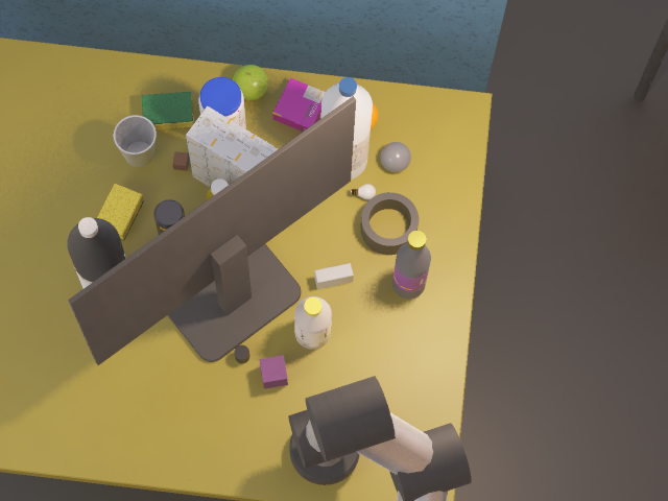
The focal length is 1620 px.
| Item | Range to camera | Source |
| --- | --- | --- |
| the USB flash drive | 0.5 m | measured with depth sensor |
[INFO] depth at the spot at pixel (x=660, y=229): 3.7 m
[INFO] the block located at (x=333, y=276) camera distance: 2.9 m
